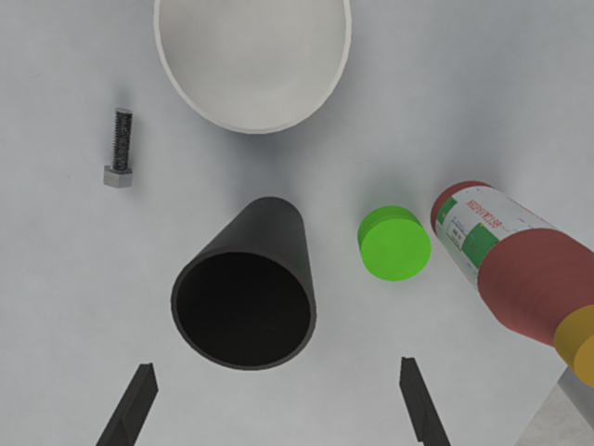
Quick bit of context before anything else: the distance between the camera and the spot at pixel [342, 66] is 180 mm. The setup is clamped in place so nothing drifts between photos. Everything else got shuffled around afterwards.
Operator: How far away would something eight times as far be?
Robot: 1440 mm
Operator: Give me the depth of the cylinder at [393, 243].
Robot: 216 mm
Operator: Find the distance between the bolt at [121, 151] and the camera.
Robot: 218 mm
